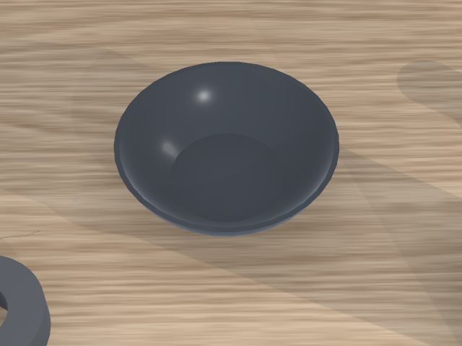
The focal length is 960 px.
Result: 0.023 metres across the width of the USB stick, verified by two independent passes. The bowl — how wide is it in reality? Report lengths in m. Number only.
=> 0.121
